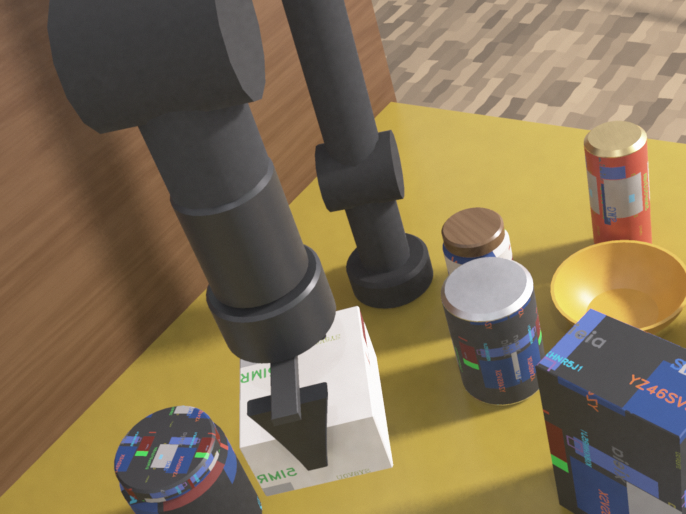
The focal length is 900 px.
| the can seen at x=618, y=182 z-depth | 78.6 cm |
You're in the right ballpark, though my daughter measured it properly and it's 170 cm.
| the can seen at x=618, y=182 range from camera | 170 cm |
